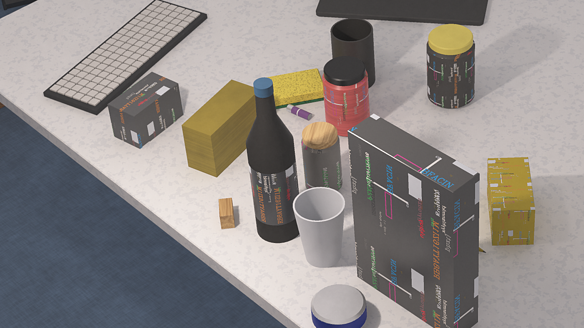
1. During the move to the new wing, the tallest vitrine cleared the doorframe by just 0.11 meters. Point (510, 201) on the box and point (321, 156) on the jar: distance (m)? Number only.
0.32
